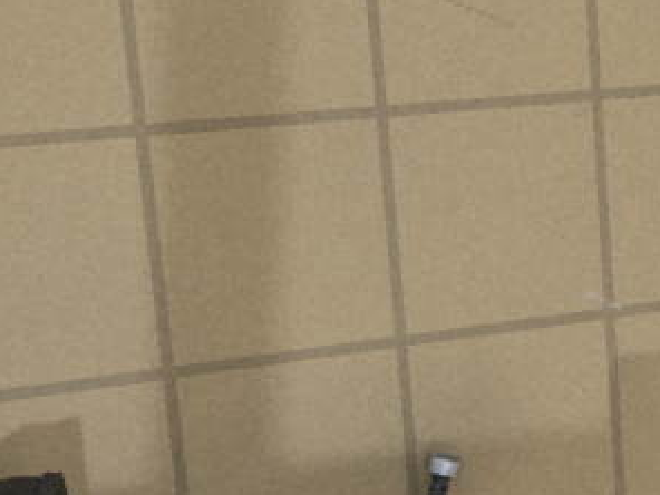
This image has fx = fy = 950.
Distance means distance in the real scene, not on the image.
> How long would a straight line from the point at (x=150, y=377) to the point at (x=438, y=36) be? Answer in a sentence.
Between the point at (x=150, y=377) and the point at (x=438, y=36), the distance is 0.063 m.
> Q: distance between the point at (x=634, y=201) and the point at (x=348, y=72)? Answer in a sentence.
As the crow flies, the point at (x=634, y=201) to the point at (x=348, y=72) is 0.049 m.
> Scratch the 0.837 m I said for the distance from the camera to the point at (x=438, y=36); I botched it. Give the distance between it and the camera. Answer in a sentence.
The depth of the point at (x=438, y=36) is 0.136 m.
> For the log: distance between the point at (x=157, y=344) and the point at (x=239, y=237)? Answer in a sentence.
As the crow flies, the point at (x=157, y=344) to the point at (x=239, y=237) is 0.019 m.
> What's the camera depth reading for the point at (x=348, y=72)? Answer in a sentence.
The point at (x=348, y=72) has a depth from the camera of 0.134 m.
